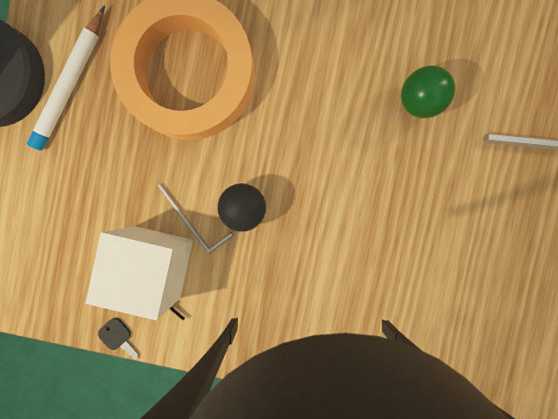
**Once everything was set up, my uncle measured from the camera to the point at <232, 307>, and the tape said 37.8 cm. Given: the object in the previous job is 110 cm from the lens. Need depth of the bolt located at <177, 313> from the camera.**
The depth is 37.2 cm.

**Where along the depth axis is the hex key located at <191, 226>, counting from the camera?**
That's 37.1 cm.

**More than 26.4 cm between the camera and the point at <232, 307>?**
Yes.

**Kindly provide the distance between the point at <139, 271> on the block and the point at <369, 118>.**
It comes to 28.8 cm.

